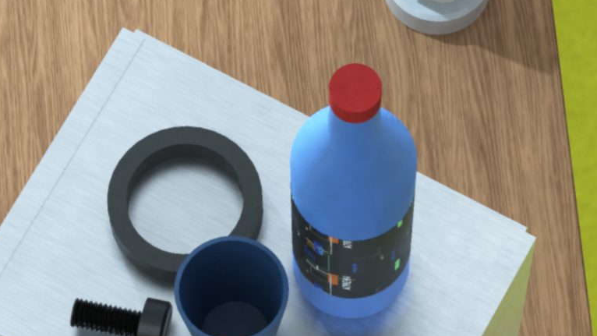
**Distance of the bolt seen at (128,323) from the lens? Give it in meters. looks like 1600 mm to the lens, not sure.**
2.07 m

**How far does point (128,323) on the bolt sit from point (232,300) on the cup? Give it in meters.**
0.07 m

